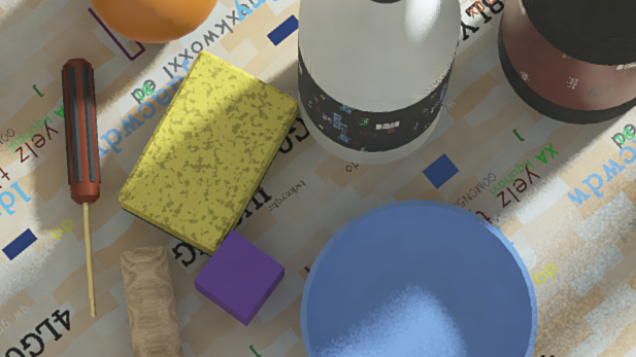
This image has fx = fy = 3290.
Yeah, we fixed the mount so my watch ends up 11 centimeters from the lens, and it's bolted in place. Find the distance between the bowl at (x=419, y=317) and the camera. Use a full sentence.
Seen from the camera, the bowl at (x=419, y=317) lies at a depth of 169 centimeters.
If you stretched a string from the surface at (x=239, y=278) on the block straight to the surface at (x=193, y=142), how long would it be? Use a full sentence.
The 3D distance between the surface at (x=239, y=278) on the block and the surface at (x=193, y=142) comes to 7 centimeters.
